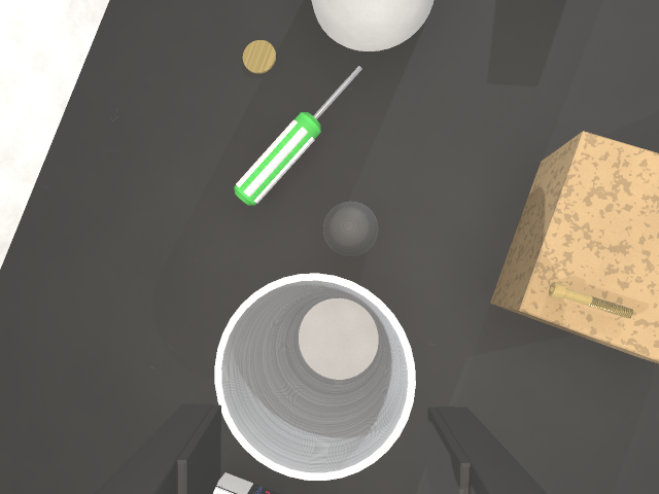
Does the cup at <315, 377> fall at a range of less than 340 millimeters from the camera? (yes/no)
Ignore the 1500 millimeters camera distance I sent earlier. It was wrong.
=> yes
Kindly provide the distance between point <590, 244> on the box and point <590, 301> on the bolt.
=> 28 millimeters
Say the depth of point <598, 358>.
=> 252 millimeters
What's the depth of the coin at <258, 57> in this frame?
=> 290 millimeters
